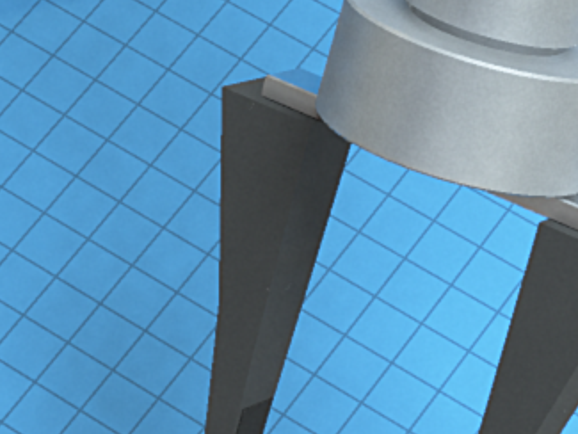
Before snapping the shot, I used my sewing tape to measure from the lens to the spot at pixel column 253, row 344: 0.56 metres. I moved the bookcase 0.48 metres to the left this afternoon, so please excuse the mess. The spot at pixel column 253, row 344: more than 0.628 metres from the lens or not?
no
